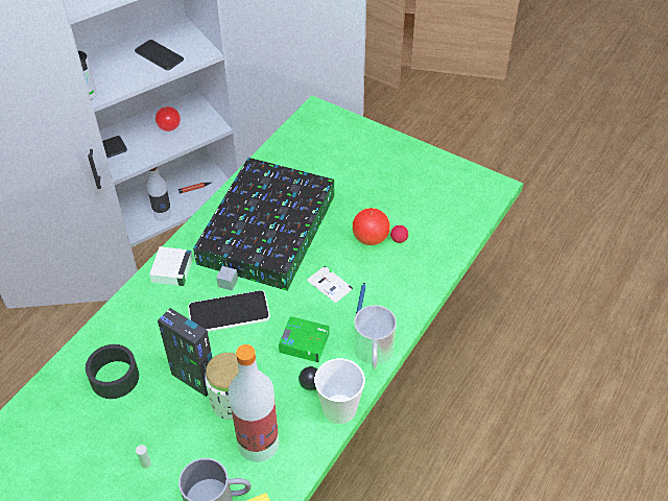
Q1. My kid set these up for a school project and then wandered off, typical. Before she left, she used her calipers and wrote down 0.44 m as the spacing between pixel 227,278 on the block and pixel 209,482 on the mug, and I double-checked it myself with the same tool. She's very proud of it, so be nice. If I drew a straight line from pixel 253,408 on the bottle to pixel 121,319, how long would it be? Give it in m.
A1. 0.47 m

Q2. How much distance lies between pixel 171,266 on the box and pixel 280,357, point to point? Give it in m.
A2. 0.31 m

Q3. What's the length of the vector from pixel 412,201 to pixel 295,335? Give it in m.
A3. 0.46 m

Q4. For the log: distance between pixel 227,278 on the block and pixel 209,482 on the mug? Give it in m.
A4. 0.44 m

